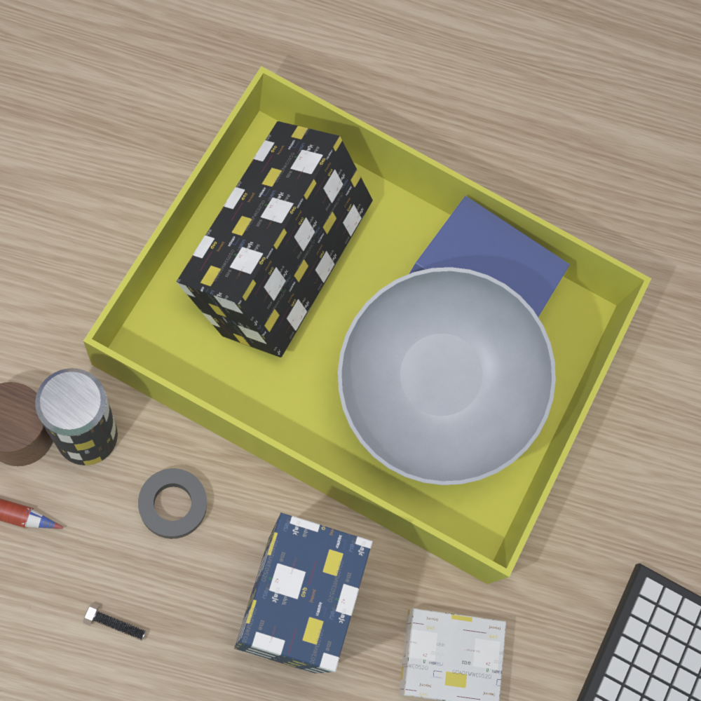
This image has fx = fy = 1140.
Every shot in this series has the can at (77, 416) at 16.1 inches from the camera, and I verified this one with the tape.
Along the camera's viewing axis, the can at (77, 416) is 16.1 inches out.
